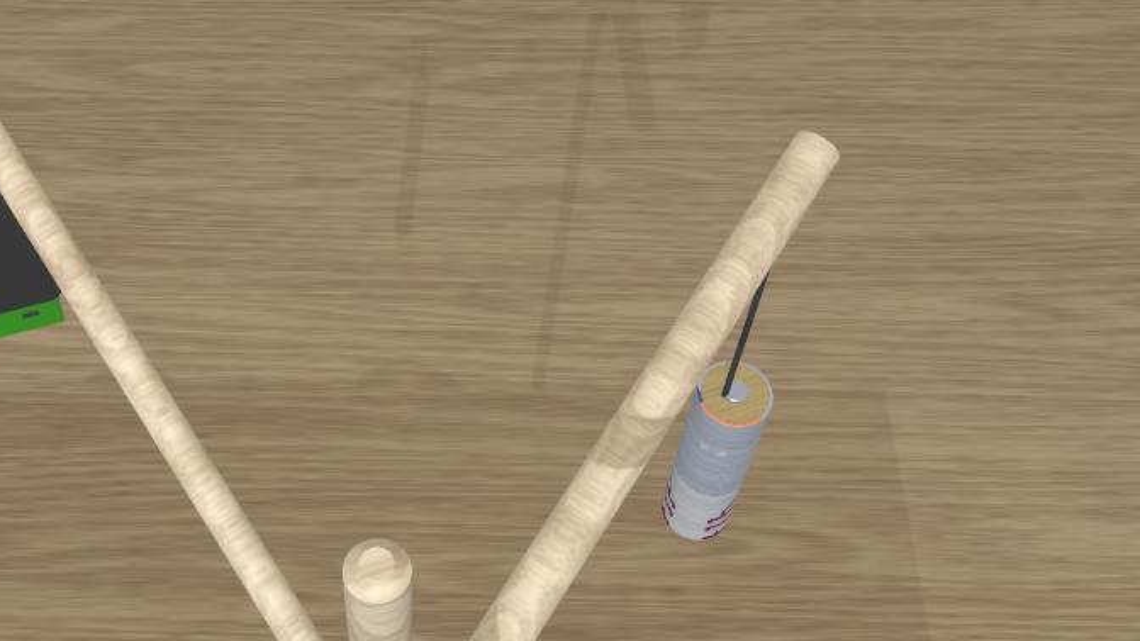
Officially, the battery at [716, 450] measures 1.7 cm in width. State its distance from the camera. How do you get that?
Actual size = 1.7 cm (from the question)
Endpoints: (682, 438), (749, 463)
Size in the image = sqrt((749 - 682)^2 + (463 - 438)^2) = 72 px
Focal length ≈ 1550 px
Distance = focal length * actual size / size in the image = 1550 * 1.7 / 72 = 36.6 cm
